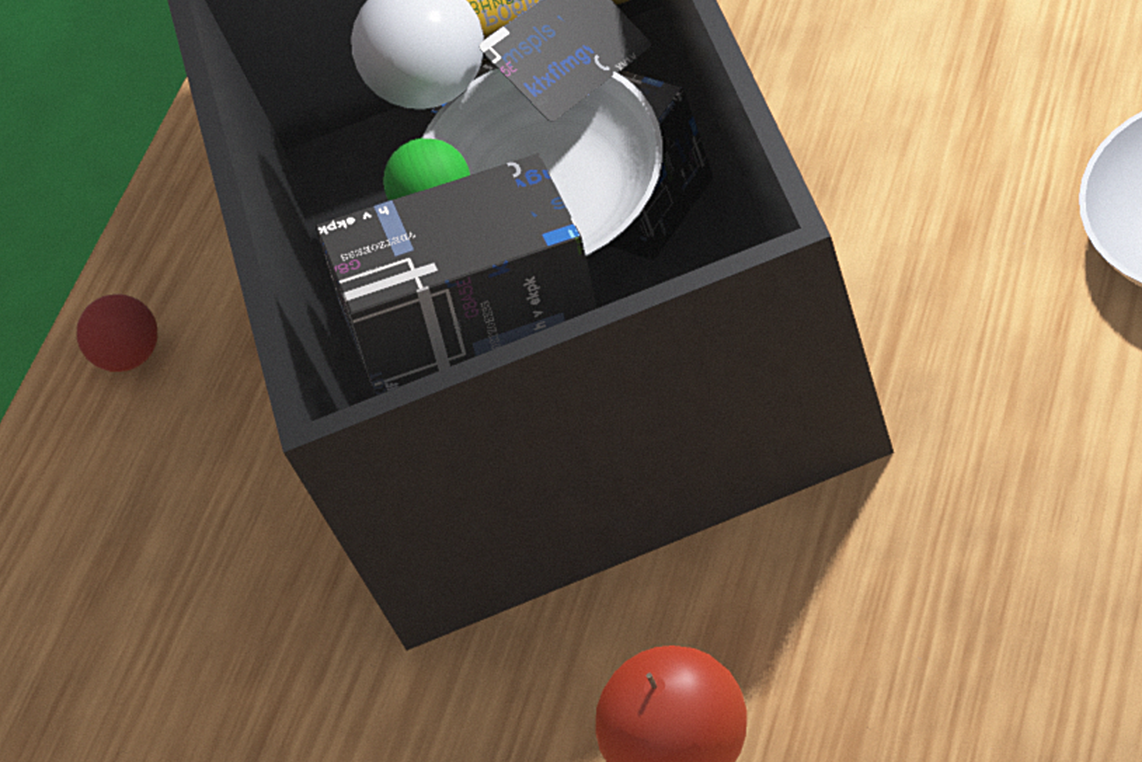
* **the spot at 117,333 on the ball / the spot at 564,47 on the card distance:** 0.3 meters
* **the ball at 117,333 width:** 0.04 meters
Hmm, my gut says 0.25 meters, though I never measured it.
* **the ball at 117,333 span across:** 0.04 meters
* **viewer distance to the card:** 1.27 meters
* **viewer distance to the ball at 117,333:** 1.33 meters
